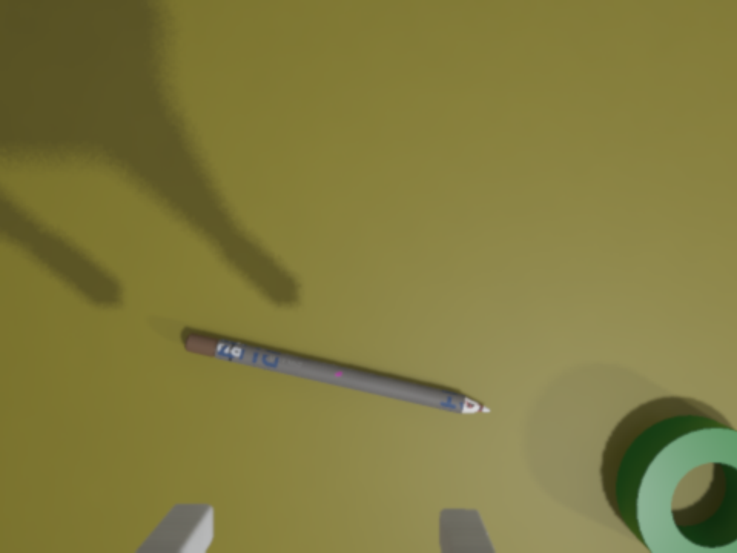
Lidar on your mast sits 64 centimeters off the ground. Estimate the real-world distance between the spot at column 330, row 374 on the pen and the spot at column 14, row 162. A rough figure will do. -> About 14 centimeters
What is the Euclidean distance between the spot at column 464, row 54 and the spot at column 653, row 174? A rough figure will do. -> About 9 centimeters
